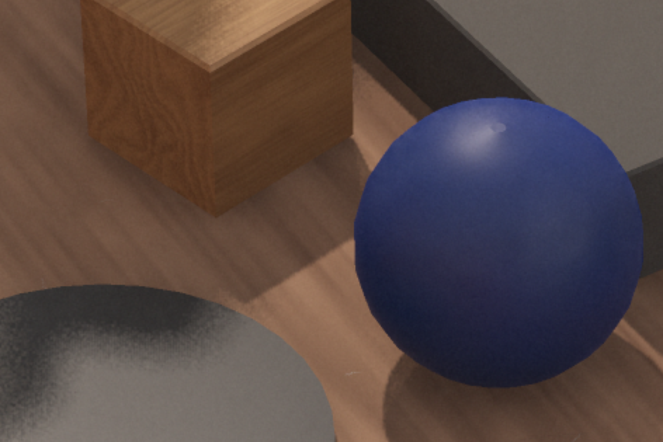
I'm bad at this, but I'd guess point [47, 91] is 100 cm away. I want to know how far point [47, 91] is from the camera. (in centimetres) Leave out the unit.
112
